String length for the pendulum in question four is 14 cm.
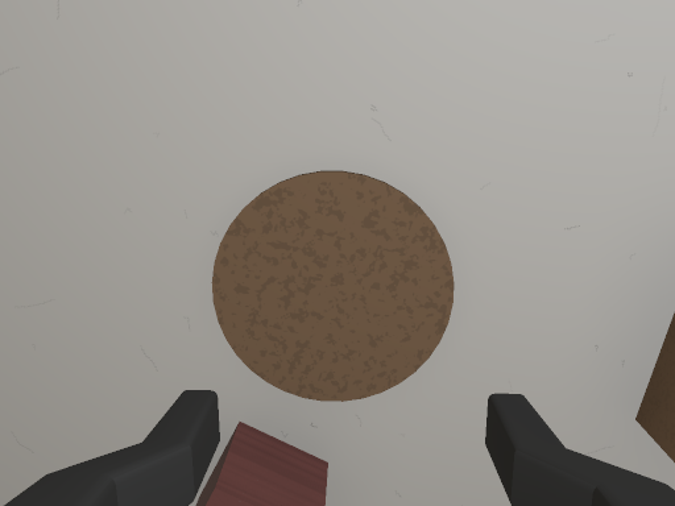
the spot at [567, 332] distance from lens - 22.4 cm
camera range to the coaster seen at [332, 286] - 21.7 cm
